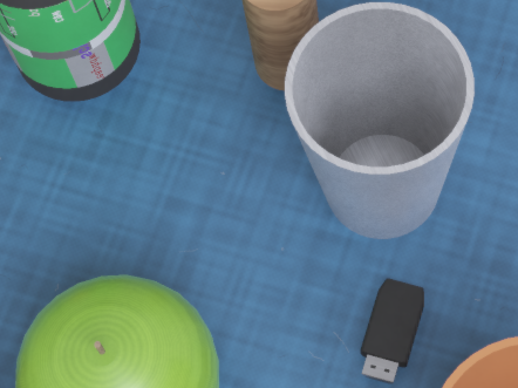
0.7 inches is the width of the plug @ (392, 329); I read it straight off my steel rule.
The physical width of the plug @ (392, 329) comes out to 0.7 inches.
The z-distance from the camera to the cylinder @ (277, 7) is 22.7 inches.
